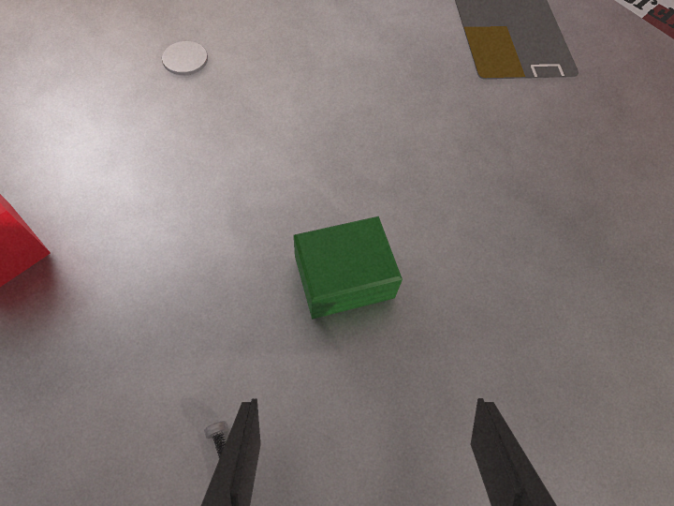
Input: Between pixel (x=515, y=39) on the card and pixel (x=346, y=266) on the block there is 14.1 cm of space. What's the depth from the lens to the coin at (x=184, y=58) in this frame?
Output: 19.2 cm from the camera.
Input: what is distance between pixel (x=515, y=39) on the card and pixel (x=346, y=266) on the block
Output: It's 14.1 cm.
